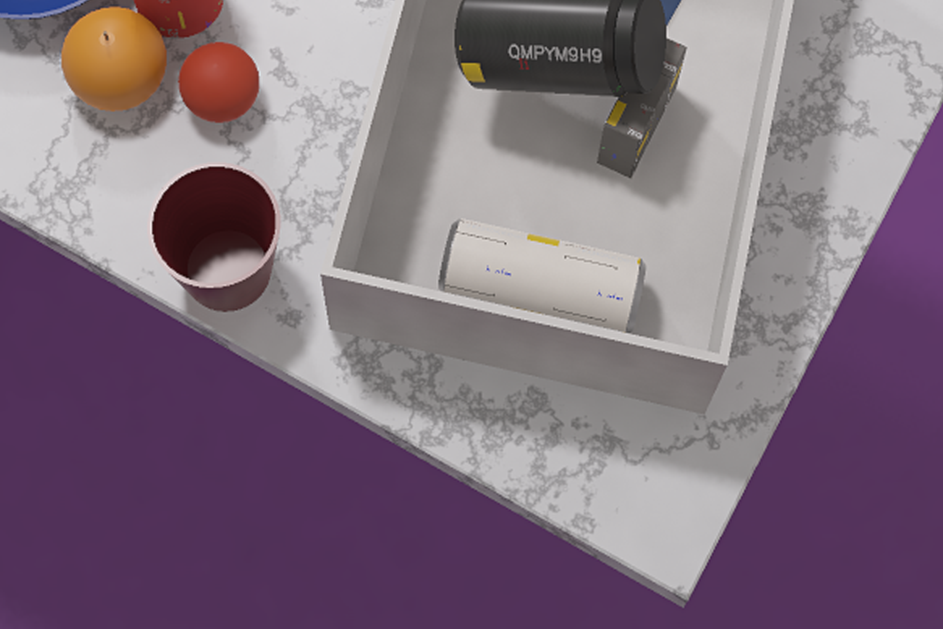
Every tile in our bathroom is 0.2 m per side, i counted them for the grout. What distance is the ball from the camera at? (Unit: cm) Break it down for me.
Actual span ≈ 5.5 cm
Edges: (190, 109), (246, 53)
Span in pixels = √((246 - 190)² + (109 - 53)²) = 79 px
Focal length ≈ 2040 px
Depth = focal length × actual span / span in pixels = 2040 × 5.5 / 79 = 142.0 cm
